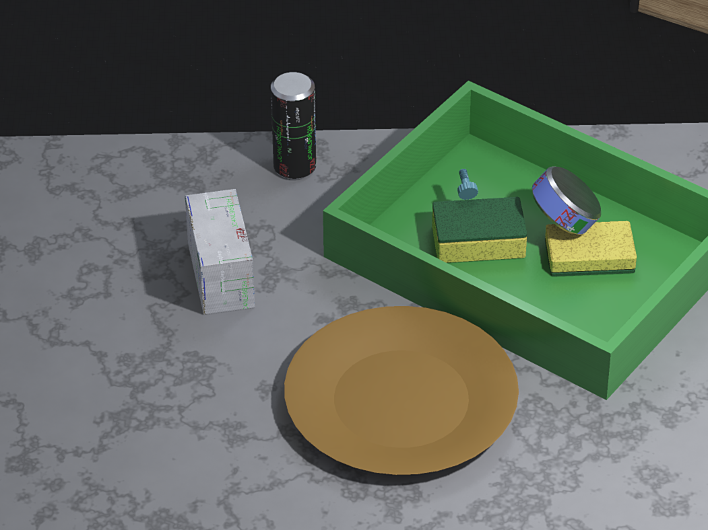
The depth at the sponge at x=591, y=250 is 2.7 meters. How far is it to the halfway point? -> 1.35 meters.
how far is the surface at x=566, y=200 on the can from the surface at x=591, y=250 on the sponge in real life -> 0.07 meters.
